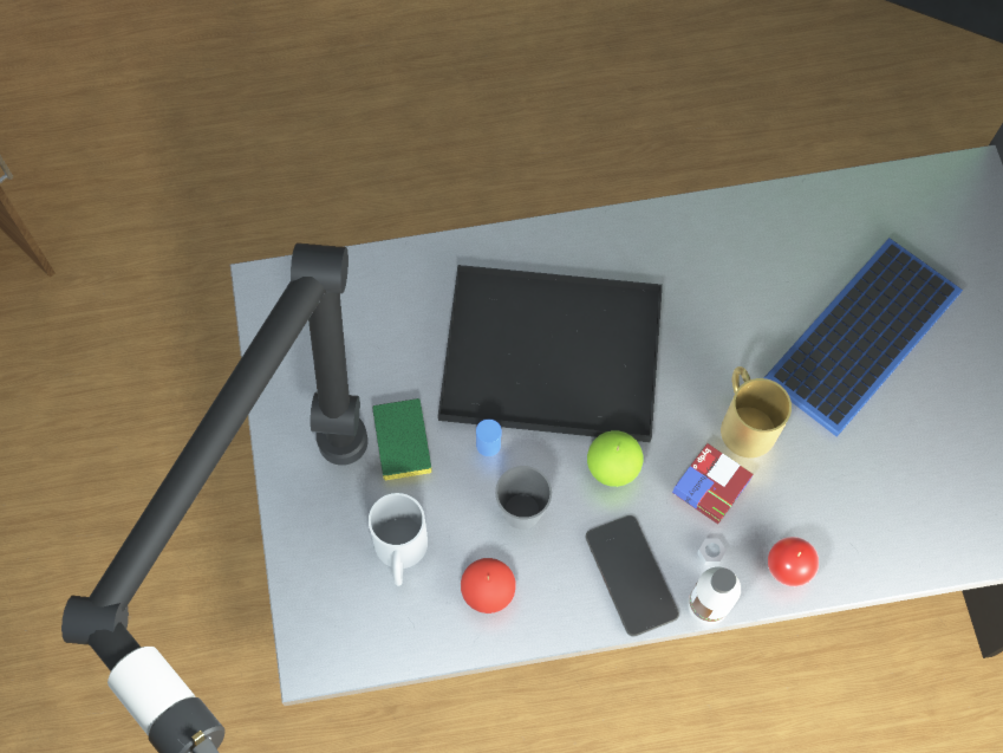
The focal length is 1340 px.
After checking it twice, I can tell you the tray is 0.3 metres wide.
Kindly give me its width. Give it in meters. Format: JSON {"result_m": 0.3}
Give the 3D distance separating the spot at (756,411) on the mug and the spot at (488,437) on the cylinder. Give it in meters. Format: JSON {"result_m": 0.39}
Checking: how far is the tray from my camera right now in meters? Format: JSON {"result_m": 1.93}
